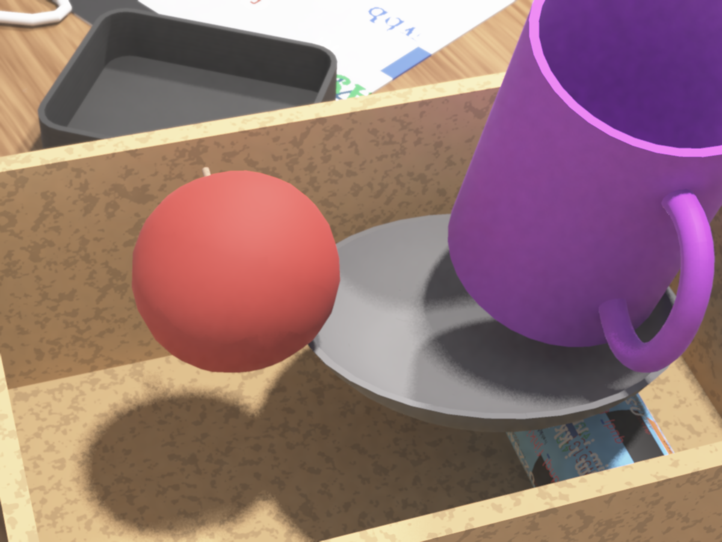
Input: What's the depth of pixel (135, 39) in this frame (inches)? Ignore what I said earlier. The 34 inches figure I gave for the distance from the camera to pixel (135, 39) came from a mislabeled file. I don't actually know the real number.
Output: 29.5 inches
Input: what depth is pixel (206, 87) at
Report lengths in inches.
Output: 29.2 inches
